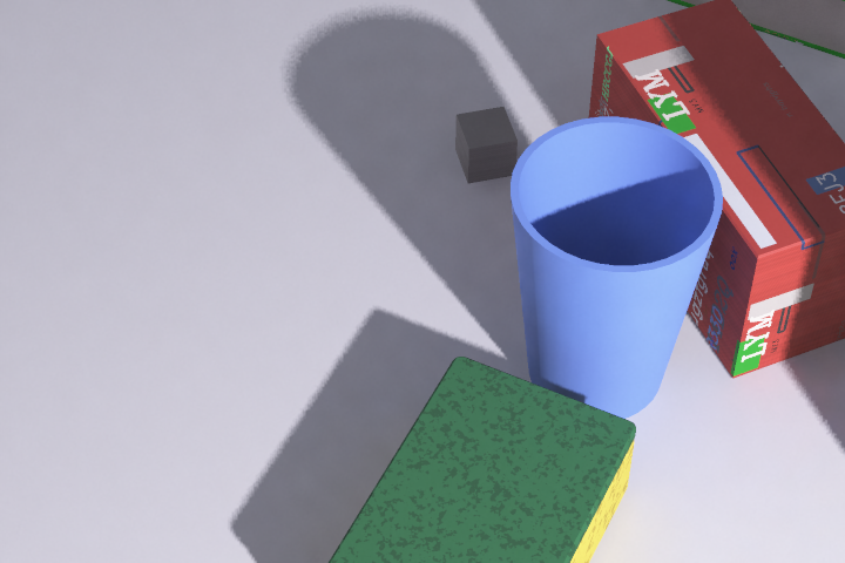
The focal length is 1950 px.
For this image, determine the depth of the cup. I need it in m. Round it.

0.75 m

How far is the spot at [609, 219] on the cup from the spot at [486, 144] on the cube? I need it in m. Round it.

0.09 m

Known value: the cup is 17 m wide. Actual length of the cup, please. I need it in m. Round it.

0.11 m

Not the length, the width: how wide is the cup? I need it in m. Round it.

About 0.07 m, going by the photo. Is 17 m a typo?

